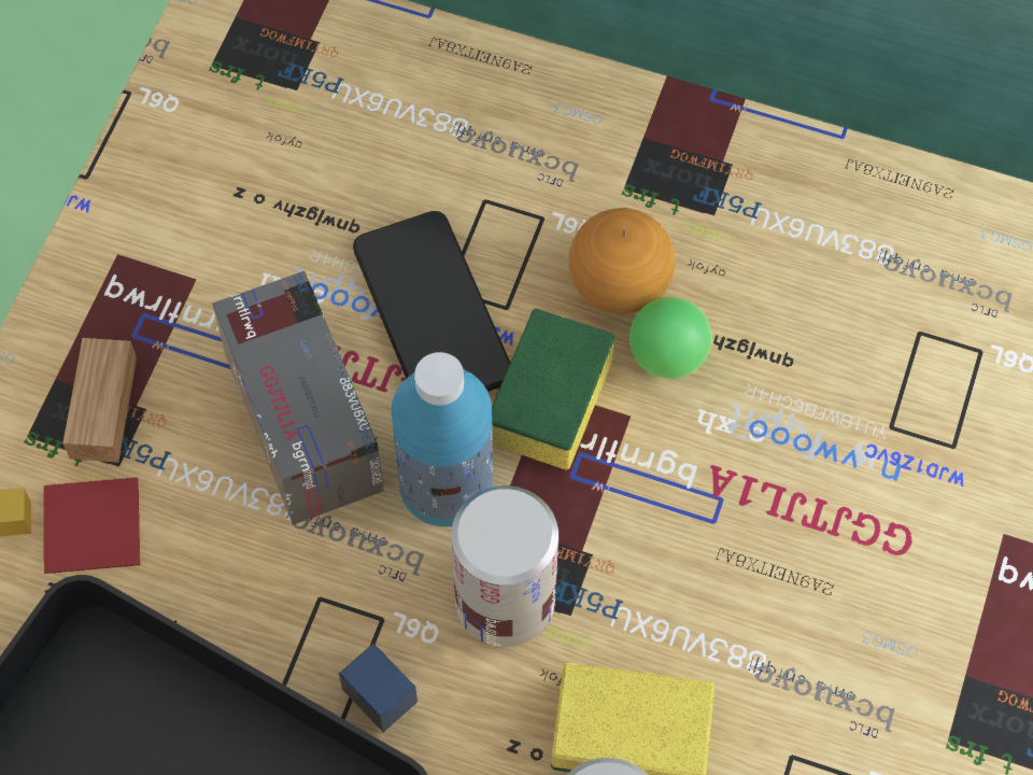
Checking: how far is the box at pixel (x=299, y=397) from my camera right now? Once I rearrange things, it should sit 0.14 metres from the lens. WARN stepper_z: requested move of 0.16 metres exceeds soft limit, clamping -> roughly 1.41 metres
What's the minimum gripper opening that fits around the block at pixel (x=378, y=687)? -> roughly 0.05 metres
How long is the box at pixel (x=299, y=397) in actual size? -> roughly 0.16 metres
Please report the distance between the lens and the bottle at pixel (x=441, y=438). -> roughly 1.34 metres
